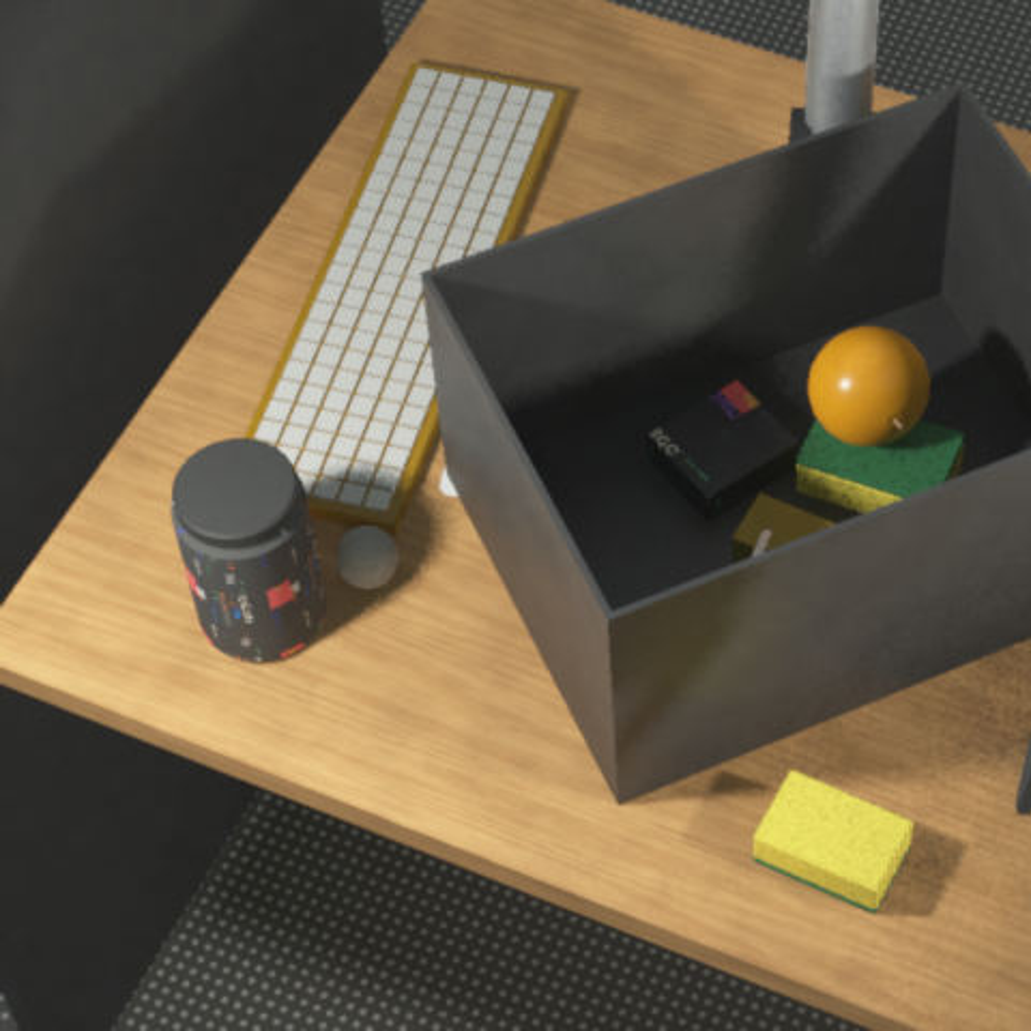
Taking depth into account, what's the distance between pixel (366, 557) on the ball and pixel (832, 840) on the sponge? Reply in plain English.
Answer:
0.38 m
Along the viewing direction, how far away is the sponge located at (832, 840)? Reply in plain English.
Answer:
About 1.82 m from the camera.
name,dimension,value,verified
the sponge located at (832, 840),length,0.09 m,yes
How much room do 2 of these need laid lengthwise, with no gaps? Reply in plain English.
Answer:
Going by the figure you gave, it's 0.18 m.
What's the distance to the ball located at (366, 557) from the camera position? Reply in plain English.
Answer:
1.92 m.
